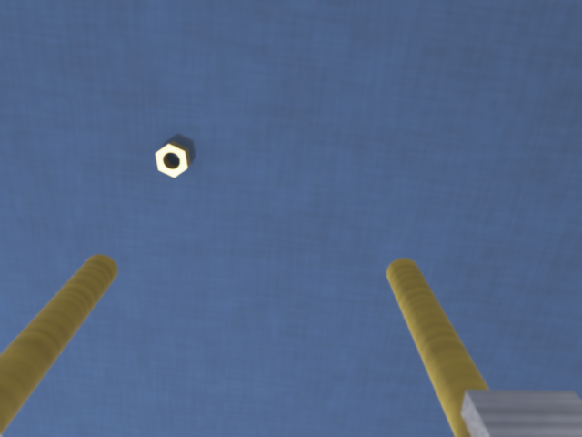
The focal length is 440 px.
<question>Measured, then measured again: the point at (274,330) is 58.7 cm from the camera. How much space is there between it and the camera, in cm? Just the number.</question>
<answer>58.7</answer>
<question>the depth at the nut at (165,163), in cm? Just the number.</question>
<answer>49.6</answer>
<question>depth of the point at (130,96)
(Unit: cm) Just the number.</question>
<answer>48</answer>
